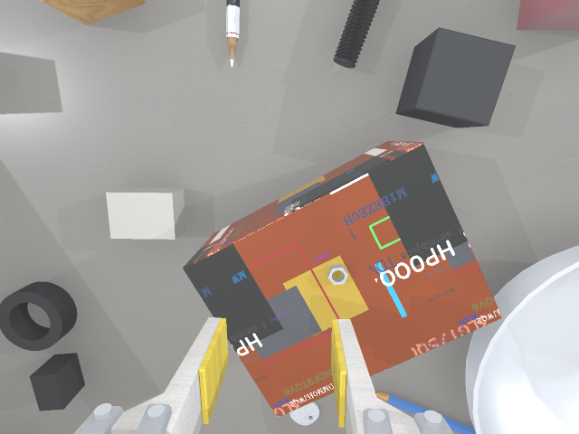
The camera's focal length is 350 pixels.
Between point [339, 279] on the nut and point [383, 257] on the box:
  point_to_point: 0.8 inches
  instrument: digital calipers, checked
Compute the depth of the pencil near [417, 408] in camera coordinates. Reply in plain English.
8.8 inches from the camera.
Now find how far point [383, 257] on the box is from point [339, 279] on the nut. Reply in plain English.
0.8 inches
